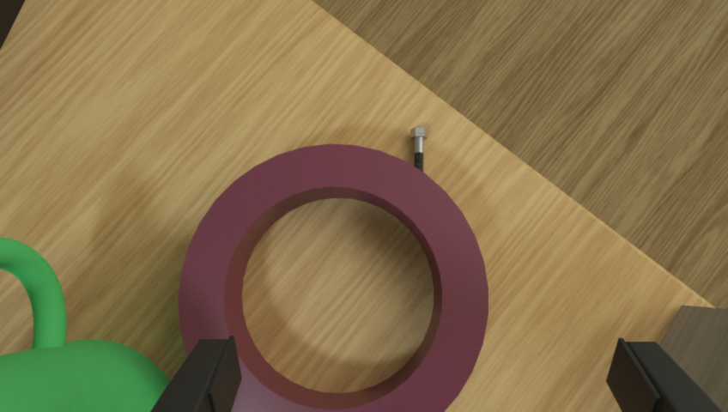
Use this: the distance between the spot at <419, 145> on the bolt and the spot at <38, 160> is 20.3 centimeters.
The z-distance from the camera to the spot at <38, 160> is 25.8 centimeters.
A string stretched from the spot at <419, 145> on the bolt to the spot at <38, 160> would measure 20.3 centimeters.
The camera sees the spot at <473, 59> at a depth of 121.3 centimeters.
